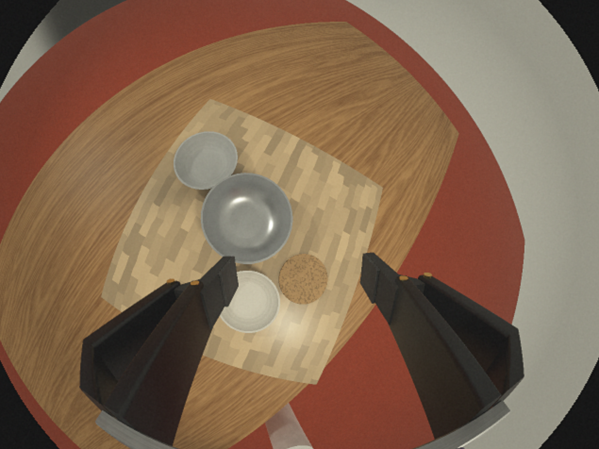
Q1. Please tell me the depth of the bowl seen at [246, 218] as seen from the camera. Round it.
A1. That's 34 centimeters.

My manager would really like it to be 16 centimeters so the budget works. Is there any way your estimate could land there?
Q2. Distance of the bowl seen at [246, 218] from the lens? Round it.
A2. I'd say 34 centimeters.

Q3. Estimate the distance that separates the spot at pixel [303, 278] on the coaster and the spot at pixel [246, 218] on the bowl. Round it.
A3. I'd say 14 centimeters.

